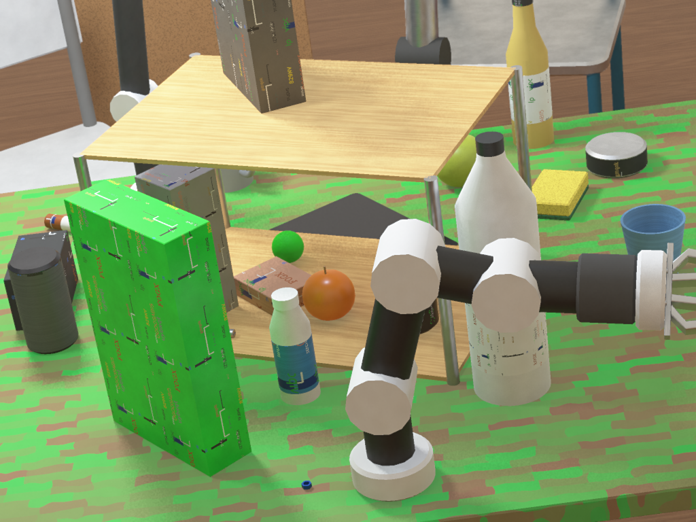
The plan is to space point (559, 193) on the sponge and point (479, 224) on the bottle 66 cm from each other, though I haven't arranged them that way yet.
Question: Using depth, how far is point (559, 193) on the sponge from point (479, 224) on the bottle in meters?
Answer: 0.52 m.

